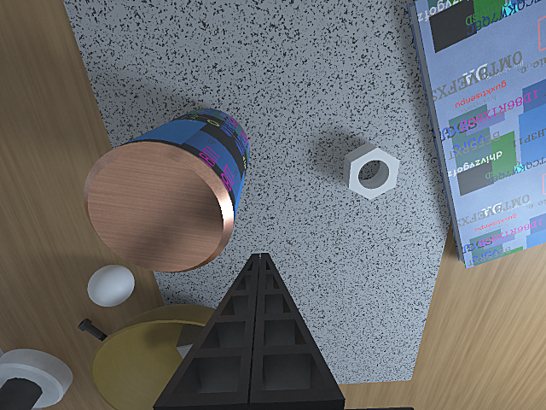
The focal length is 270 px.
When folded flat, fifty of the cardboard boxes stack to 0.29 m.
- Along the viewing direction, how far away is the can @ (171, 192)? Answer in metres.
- 0.11 m
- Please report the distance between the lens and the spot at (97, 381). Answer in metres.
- 0.28 m
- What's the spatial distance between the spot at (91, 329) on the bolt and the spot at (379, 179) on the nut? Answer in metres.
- 0.35 m
